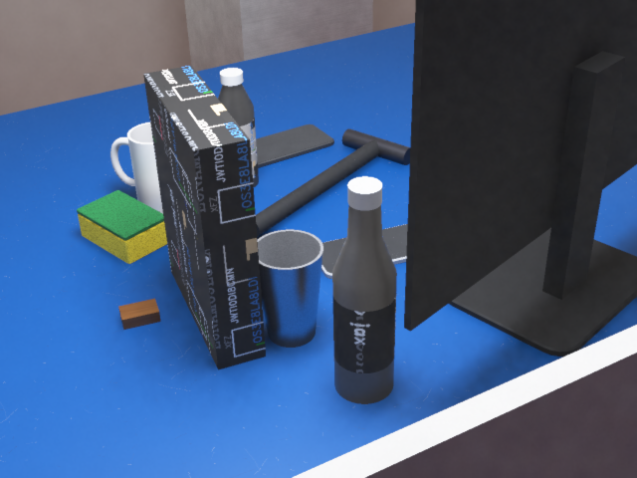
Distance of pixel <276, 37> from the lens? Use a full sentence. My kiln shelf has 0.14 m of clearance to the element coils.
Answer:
Seen from the camera, pixel <276, 37> lies at a depth of 2.281 m.
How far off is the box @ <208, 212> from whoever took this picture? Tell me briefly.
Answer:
The camera depth at the box @ <208, 212> is 0.816 m.
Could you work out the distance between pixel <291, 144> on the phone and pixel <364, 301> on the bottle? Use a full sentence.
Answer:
The Euclidean distance from pixel <291, 144> on the phone to pixel <364, 301> on the bottle measures 0.571 m.
